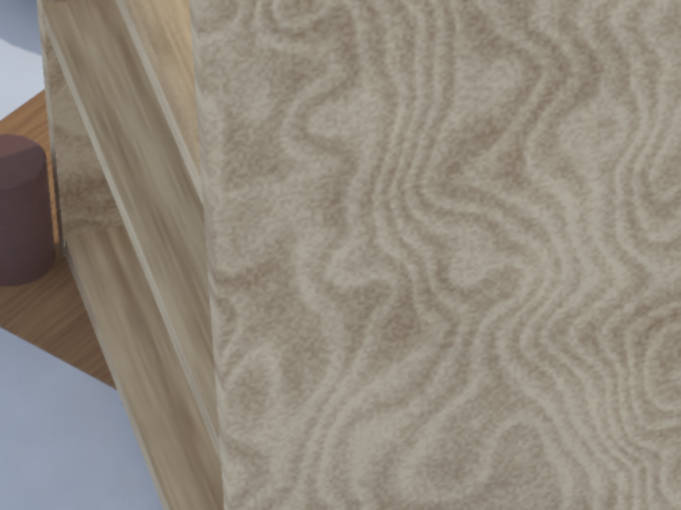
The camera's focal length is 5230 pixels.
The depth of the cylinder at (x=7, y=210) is 256 cm.
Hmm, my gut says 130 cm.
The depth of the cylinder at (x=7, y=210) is 256 cm.
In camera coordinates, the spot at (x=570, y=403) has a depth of 229 cm.
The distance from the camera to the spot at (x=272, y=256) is 219 cm.
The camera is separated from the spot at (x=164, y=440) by 248 cm.
